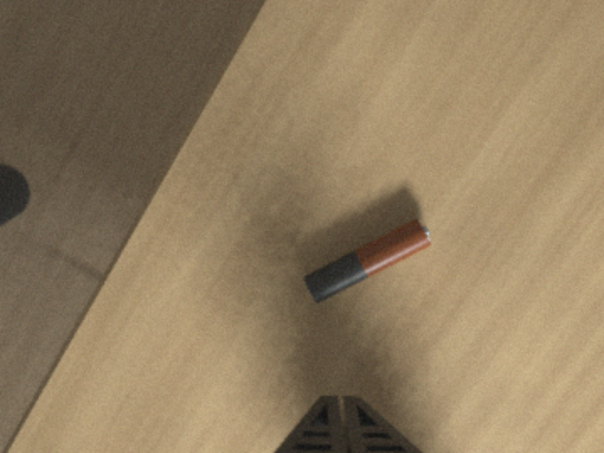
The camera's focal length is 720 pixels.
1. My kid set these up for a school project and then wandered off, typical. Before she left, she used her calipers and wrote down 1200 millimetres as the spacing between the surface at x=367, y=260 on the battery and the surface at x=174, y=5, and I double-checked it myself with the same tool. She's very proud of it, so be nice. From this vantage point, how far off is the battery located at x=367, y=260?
About 313 millimetres
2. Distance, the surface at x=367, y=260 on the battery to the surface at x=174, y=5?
1200 millimetres
